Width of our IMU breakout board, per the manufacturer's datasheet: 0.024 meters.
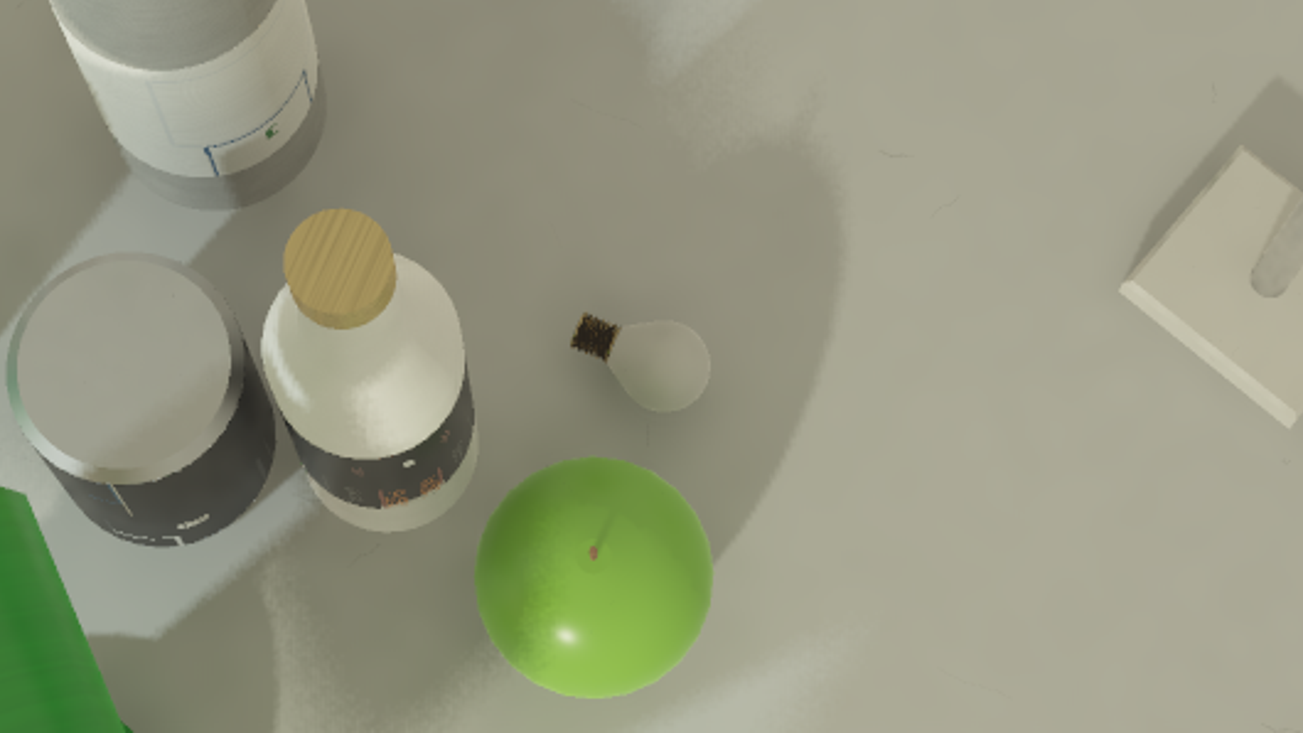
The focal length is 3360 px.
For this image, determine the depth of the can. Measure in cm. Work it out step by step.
Real span ≈ 7.1 cm
Endpoints: (47, 464), (241, 335)
Span in the image = √((241 - 47)² + (464 - 335)²) = 233 px
Depth = focal length · real span / span in the image = 3360 · 7.1 / 233 = 102.4 cm
